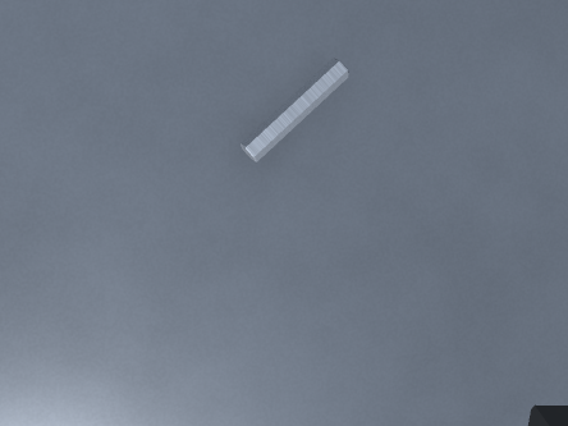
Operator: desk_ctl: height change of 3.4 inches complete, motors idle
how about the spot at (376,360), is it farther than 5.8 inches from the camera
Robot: Yes
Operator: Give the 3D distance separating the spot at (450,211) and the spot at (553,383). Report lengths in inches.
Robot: Approx. 2.2 inches
